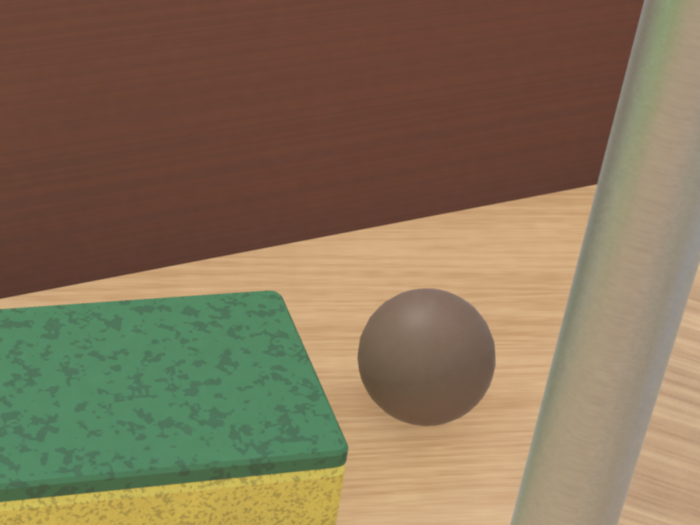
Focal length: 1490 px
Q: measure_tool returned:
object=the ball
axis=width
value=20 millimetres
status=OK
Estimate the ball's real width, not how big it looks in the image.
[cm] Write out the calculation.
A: Physical span ~ 2.0 cm, as given
No estimate is needed, so the answer is 2.0 cm.
